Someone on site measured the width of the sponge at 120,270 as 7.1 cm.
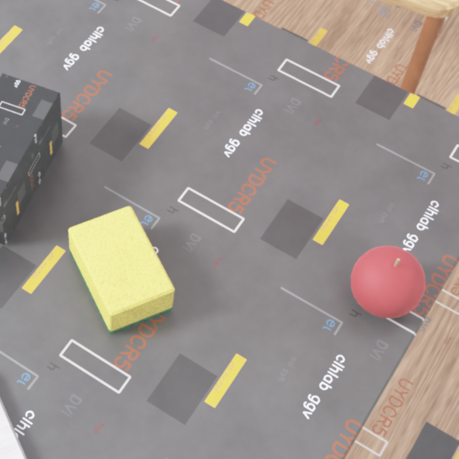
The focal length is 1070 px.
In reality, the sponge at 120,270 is 7.1 cm wide.
